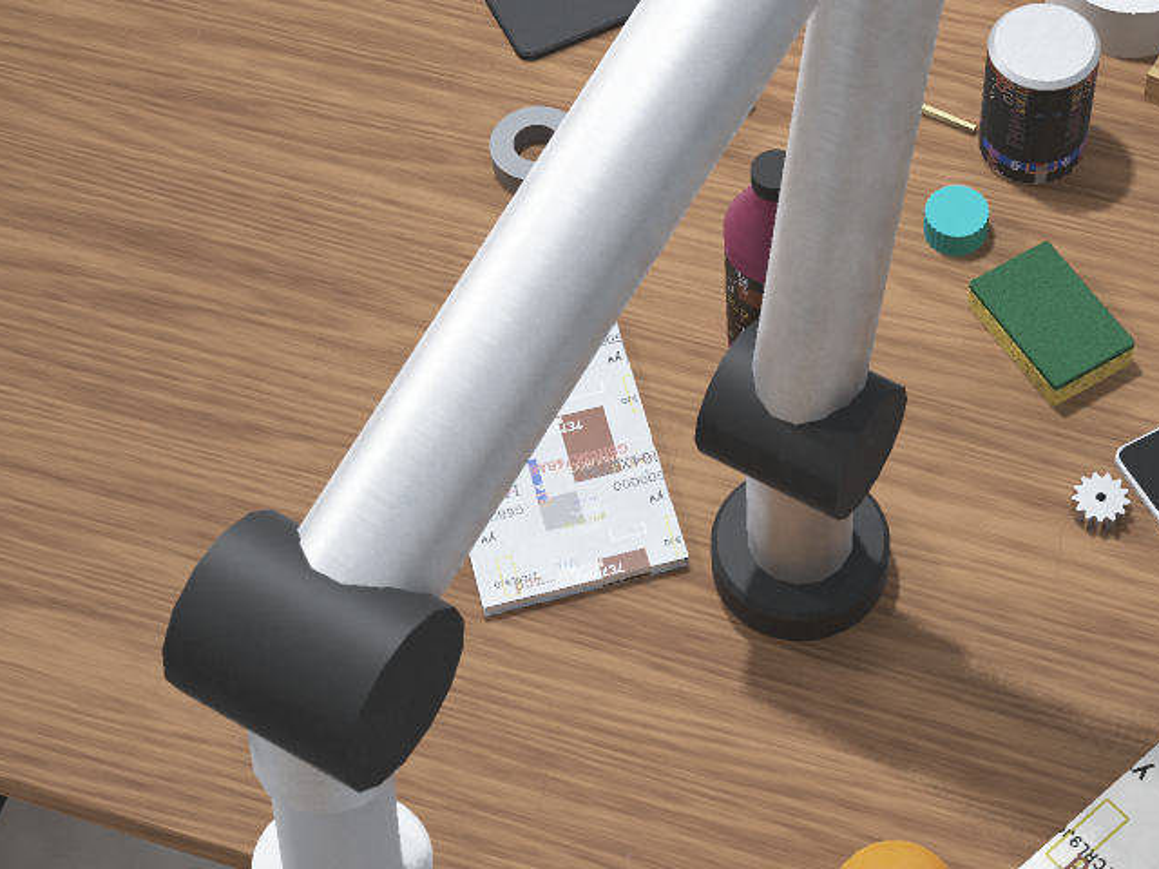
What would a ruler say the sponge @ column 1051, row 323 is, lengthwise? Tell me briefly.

Somewhere around 10 cm.

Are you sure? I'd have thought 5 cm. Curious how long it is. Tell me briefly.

About 10 cm, I think.

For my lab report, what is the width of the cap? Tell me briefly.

Around 4 cm across.

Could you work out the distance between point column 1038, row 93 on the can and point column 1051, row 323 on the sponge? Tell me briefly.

It comes to 15 cm.

